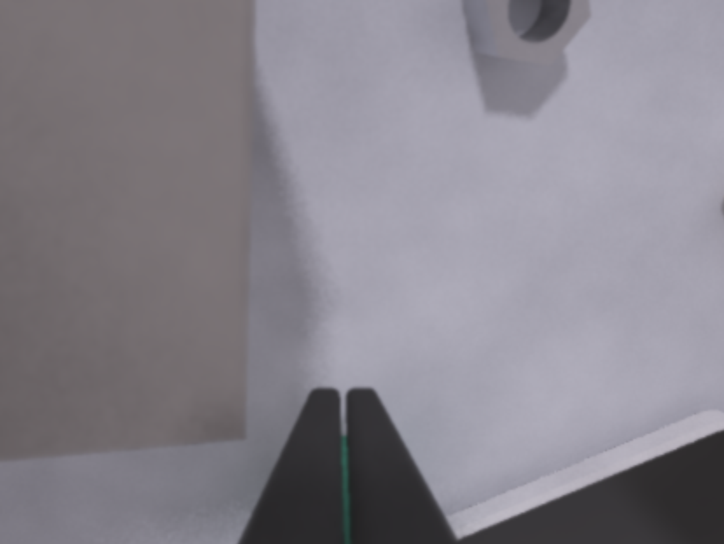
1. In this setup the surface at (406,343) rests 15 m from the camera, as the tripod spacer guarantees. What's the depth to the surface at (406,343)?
15 m can't be right. It looks like about 15.2 cm.
